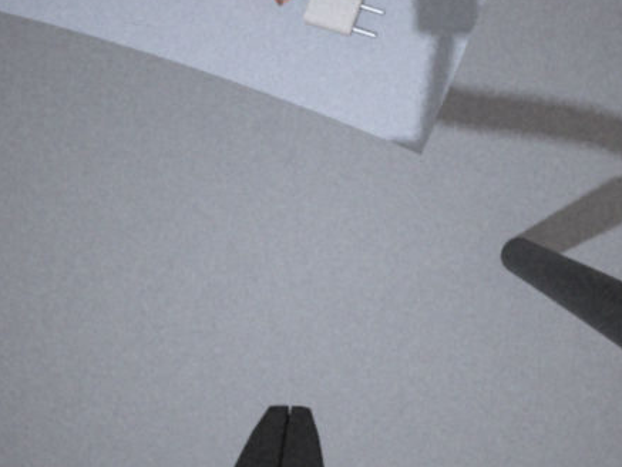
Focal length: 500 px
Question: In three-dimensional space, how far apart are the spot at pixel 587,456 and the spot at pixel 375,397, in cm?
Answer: roughly 68.6 cm

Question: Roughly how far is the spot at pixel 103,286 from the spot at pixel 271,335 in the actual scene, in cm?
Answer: roughly 47.4 cm

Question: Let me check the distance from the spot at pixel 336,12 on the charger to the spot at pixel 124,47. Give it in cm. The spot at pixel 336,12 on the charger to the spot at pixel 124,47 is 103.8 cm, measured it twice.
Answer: 103.8 cm

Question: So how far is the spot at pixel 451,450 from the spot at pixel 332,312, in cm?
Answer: roughly 52.3 cm

